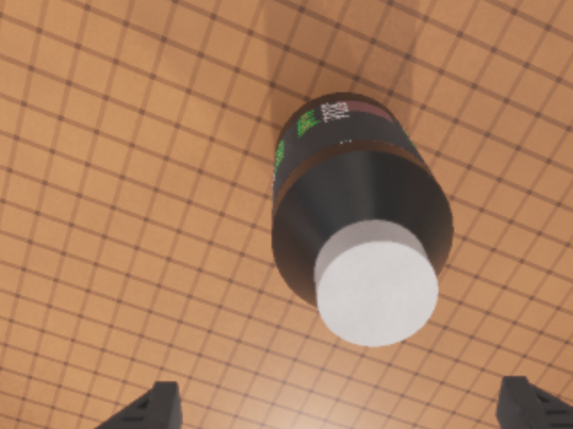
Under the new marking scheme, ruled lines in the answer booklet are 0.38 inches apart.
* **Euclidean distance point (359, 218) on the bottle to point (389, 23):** 4 inches
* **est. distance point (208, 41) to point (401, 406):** 8 inches
